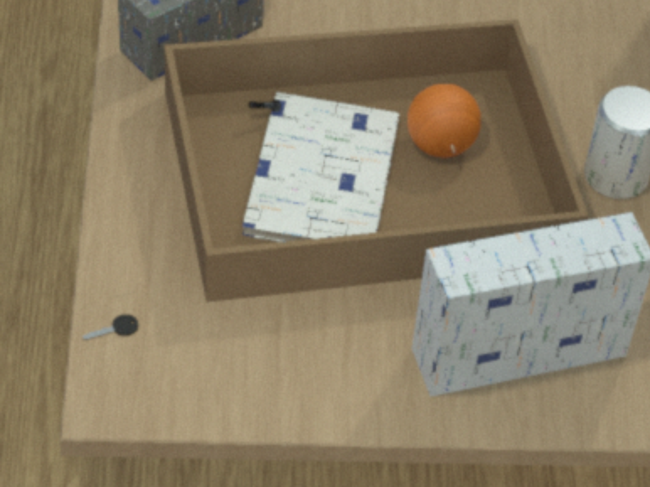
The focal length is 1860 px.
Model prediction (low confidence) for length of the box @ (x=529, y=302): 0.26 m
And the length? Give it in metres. 0.23
